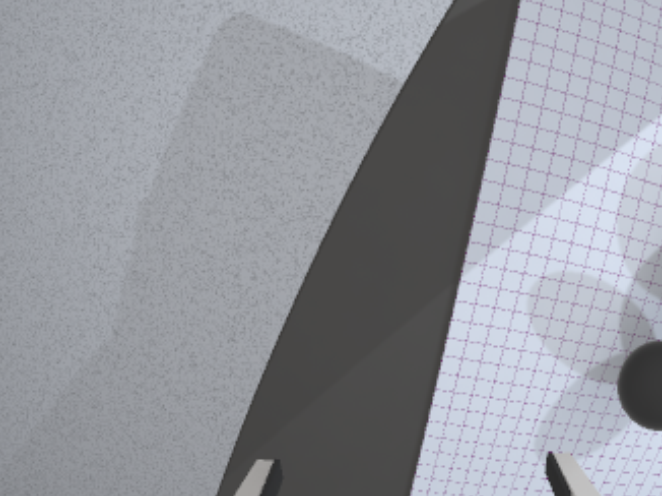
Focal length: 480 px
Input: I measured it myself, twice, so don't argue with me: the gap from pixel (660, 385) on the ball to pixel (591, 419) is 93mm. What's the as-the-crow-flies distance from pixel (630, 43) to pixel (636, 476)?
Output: The Euclidean distance from pixel (630, 43) to pixel (636, 476) measures 377mm.
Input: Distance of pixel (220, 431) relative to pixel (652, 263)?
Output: The direct distance between pixel (652, 263) and pixel (220, 431) works out to 1251mm.
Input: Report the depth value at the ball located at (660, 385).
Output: The distance between the lens and the ball located at (660, 385) is 263mm.
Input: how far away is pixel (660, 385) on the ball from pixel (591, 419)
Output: Measured point to point, pixel (660, 385) on the ball and pixel (591, 419) are 93mm apart.
